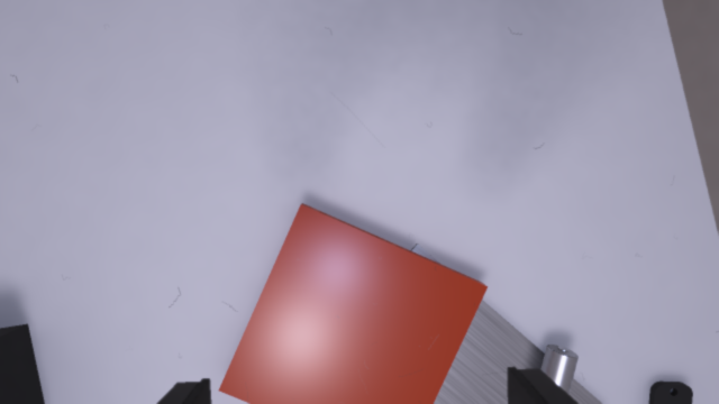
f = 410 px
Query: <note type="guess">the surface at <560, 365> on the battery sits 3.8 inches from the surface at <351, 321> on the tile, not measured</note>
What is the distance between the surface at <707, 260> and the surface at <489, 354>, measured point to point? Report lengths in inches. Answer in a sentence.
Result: The distance is about 4.8 inches.
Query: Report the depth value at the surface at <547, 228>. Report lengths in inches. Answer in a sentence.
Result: The surface at <547, 228> sits about 8.2 inches away.
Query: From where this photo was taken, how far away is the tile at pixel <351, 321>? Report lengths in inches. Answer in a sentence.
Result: Its depth is about 7.7 inches.
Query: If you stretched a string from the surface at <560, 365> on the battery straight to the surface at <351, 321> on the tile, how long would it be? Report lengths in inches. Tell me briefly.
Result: approx 4 inches
